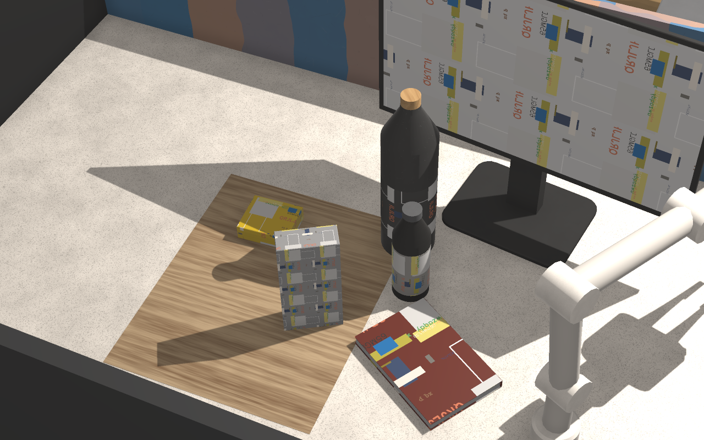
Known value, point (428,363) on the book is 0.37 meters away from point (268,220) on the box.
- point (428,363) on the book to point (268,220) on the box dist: 0.37 meters
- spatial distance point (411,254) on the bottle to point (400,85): 0.3 meters
